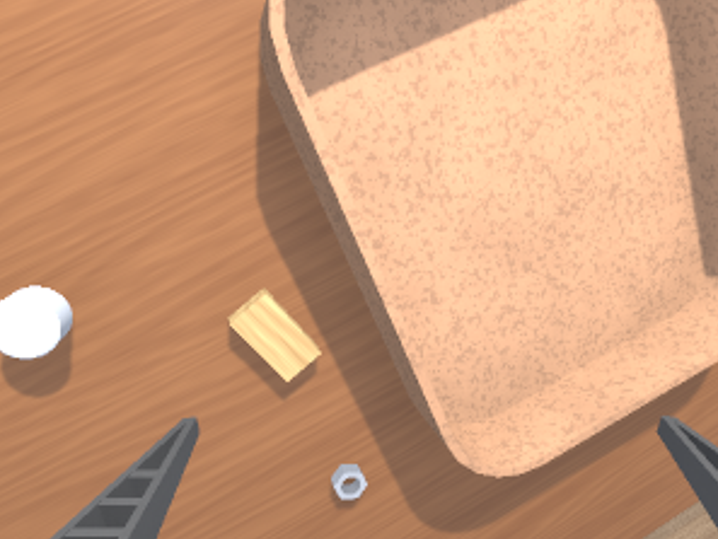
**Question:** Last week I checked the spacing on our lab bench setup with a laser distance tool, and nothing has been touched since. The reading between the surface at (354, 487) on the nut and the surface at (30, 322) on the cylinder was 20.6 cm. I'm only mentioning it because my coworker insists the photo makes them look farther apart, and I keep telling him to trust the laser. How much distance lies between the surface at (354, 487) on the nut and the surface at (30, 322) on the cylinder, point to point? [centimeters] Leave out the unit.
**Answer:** 20.6

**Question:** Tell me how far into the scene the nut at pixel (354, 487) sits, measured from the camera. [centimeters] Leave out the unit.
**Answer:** 31.7

